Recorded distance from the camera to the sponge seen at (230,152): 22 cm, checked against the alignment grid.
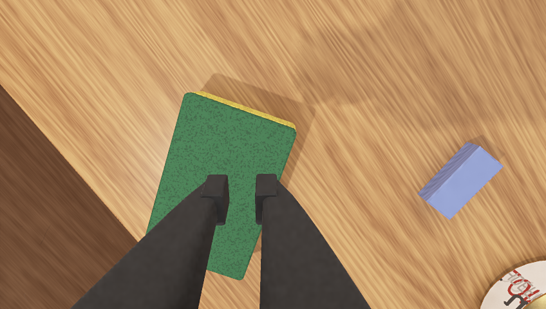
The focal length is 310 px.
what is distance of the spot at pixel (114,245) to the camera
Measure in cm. 69.4 cm from the camera.
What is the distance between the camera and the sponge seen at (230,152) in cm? That's 22 cm.
